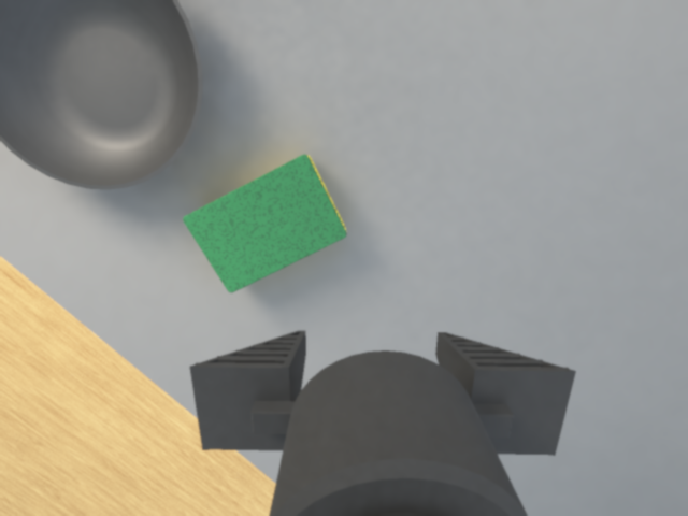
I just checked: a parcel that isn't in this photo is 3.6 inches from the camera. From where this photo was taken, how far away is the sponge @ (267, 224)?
10.3 inches
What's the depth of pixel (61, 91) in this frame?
10.1 inches
